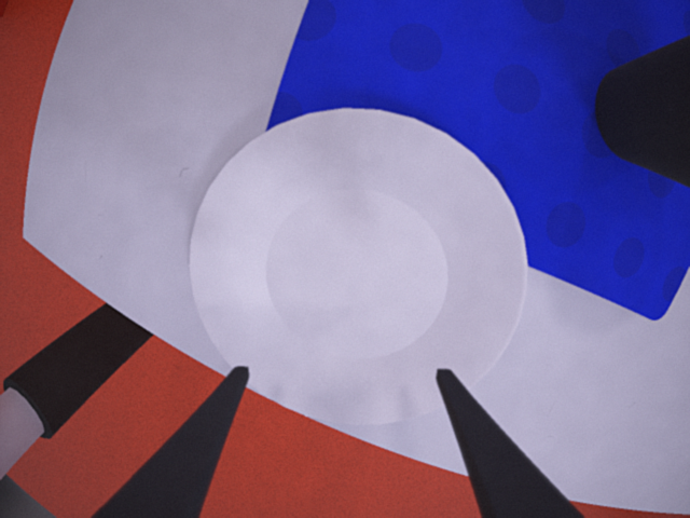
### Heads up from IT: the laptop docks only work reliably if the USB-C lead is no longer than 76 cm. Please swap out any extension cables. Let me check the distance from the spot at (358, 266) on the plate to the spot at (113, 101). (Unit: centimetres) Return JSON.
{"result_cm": 17.6}

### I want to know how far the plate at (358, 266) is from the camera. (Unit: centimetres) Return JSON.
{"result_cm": 18}

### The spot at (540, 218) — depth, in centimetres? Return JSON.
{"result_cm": 16.4}

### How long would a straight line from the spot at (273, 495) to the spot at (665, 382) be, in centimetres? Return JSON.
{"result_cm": 144.9}

